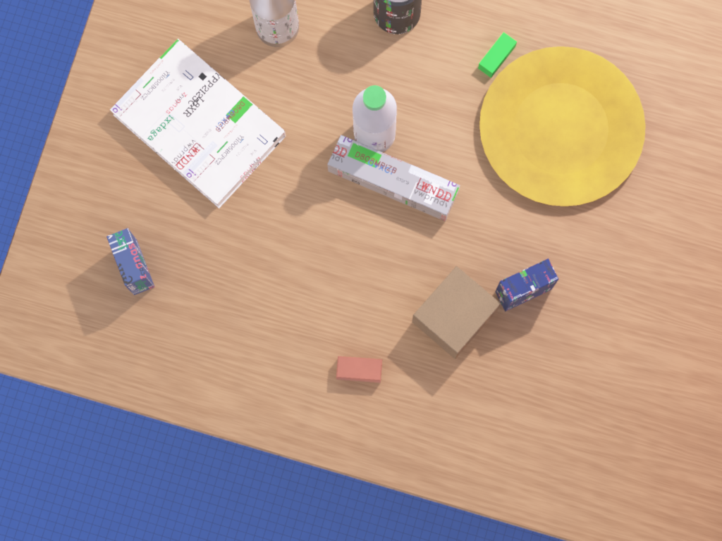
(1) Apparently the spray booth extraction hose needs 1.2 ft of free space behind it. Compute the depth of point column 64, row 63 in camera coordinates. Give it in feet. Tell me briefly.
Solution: Point column 64, row 63 is at a depth of 9.1 ft.
